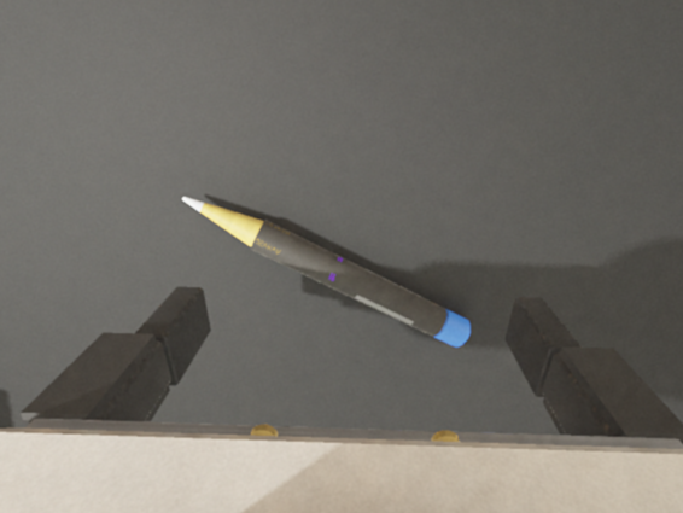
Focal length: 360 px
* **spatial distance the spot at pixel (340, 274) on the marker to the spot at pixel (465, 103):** 8.1 cm
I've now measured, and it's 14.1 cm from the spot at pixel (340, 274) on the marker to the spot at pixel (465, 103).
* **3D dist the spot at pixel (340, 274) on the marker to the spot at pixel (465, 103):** 14.1 cm
